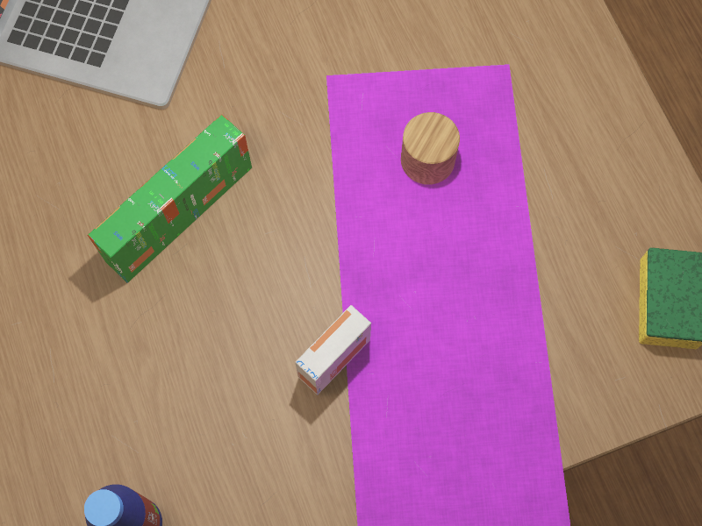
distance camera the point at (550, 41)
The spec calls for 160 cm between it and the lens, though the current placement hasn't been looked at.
Around 118.9 cm.
